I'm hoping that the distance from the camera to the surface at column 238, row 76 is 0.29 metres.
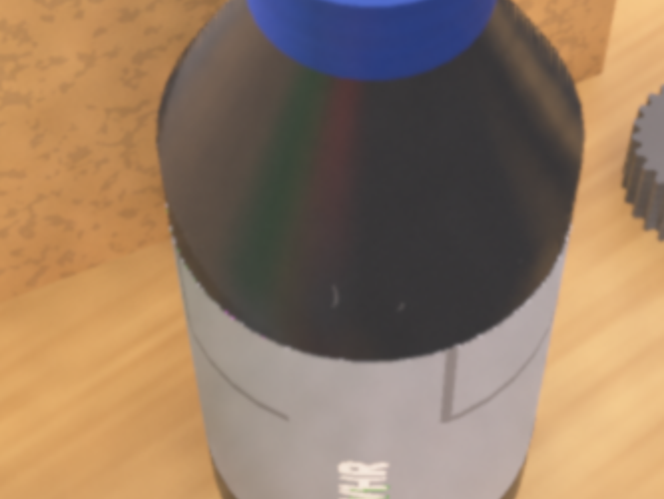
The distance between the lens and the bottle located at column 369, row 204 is 0.202 metres.
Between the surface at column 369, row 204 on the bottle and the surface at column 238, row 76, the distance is 0.022 metres.
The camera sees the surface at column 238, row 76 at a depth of 0.204 metres.
